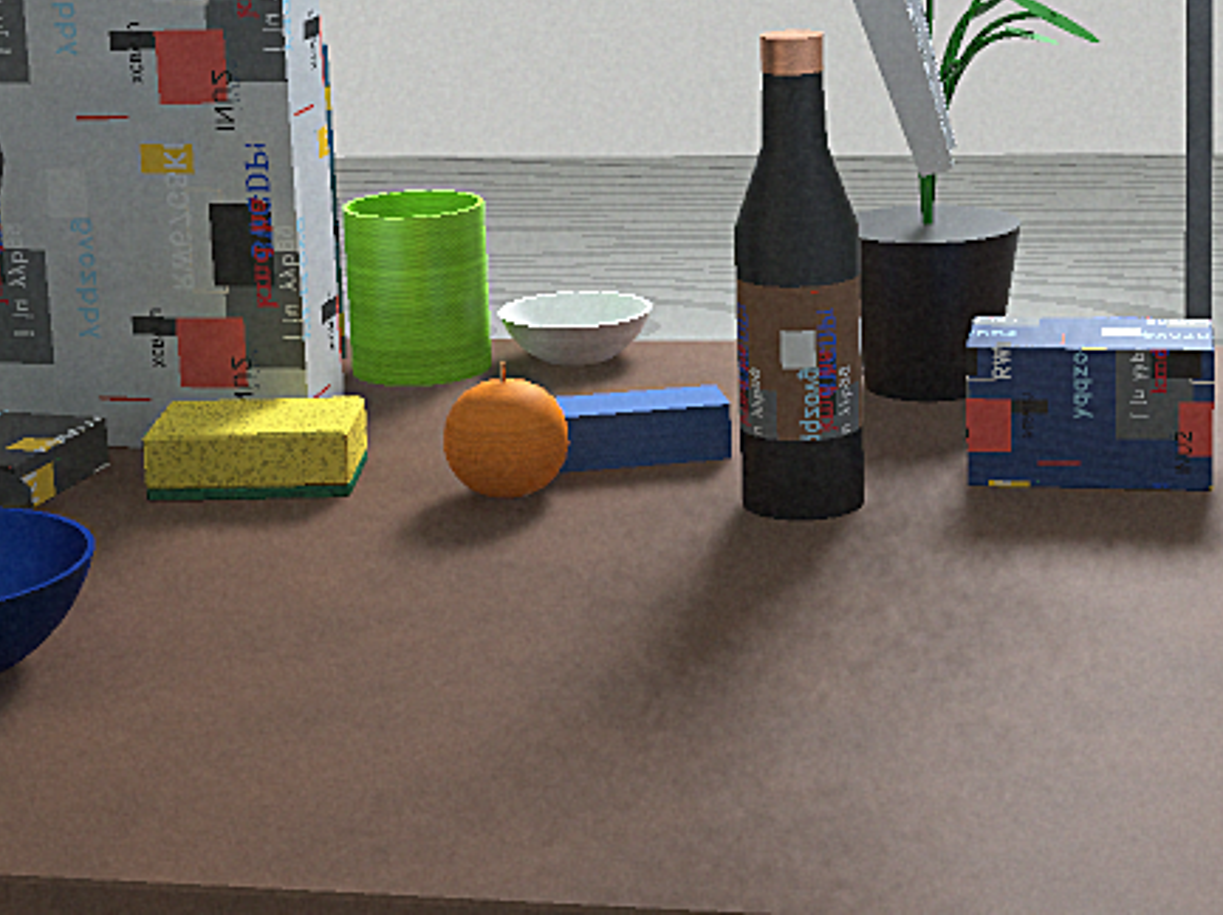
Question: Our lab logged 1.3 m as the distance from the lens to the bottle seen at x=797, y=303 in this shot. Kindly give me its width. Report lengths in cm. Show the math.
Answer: Depth ~ 130.0 cm (your figure)
Opposite edges: (735, 276), (859, 274)
Apparent size = sqrt((859 - 735)**2 + (276 - 274)**2) = 124 px
Focal length ~ 2640 px
Real size = depth * apparent size / focal length = 130.0 * 124 / 2640 = 6.1 cm
